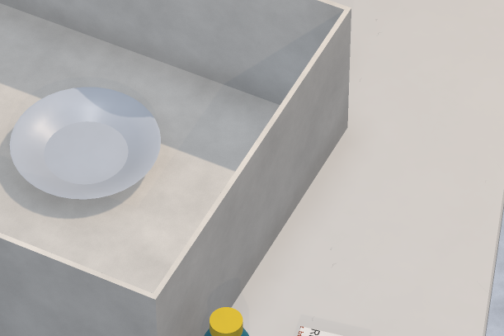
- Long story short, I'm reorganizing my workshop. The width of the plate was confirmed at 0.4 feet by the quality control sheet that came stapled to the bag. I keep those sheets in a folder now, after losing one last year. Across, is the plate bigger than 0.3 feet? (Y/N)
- Y
